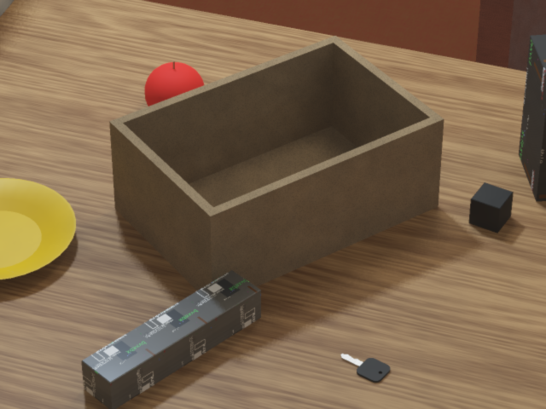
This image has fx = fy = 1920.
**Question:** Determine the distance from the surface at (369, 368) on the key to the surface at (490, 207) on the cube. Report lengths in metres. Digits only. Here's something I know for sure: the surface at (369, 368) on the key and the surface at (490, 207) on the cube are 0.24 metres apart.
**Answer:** 0.24

